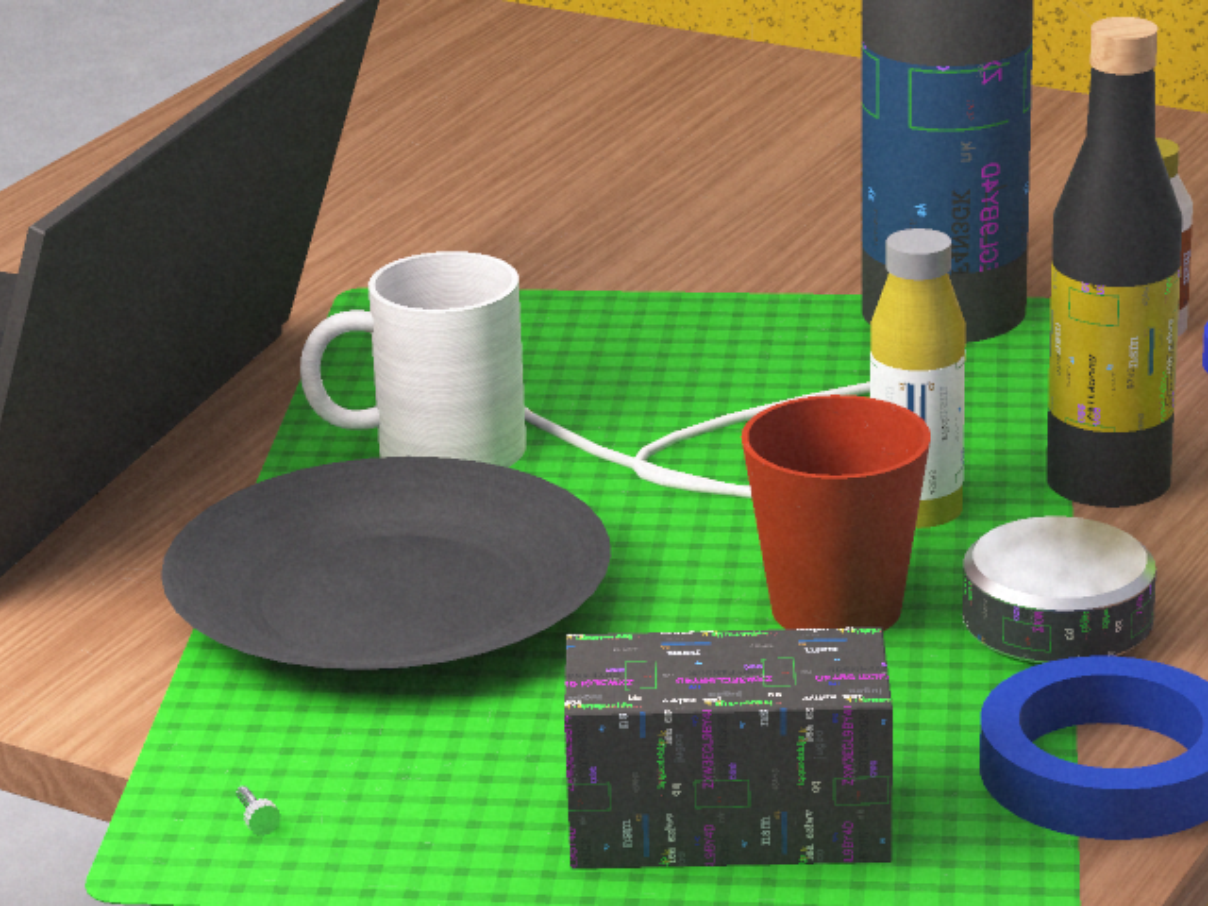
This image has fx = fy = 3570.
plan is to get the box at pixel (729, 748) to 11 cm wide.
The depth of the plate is 167 cm.
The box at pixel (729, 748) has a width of 13 cm.
